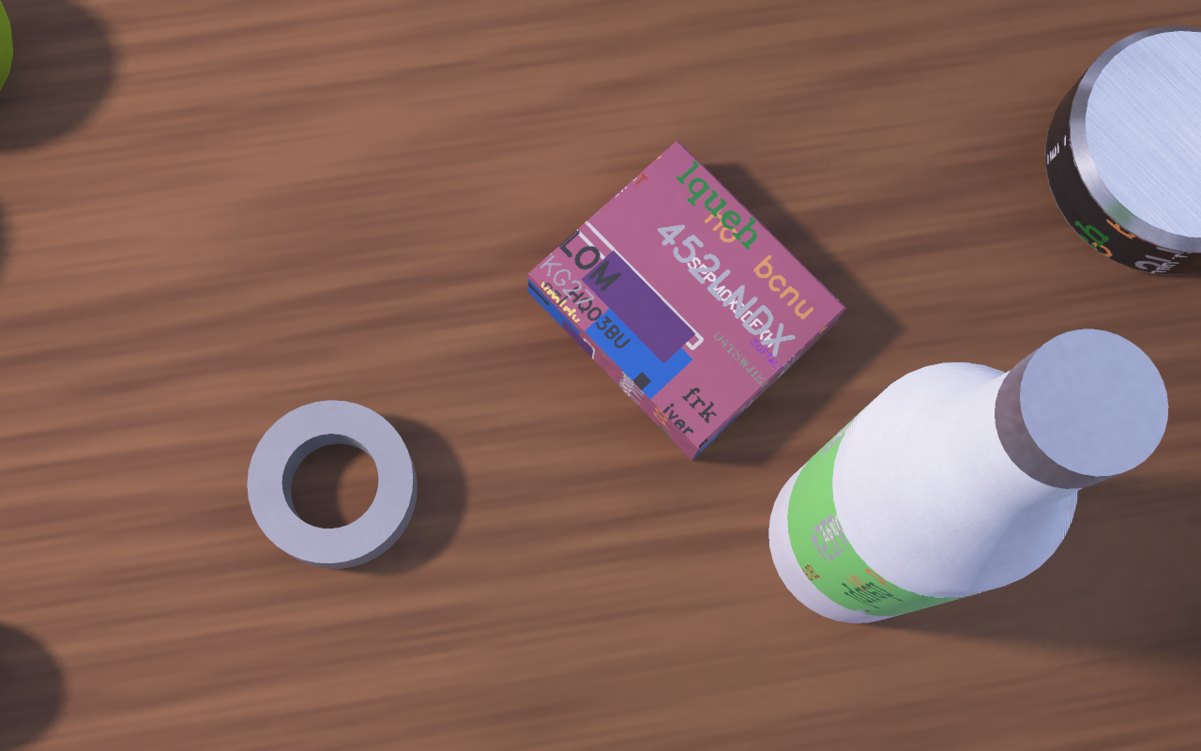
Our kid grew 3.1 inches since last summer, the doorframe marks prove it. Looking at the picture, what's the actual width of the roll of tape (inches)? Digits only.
2.1
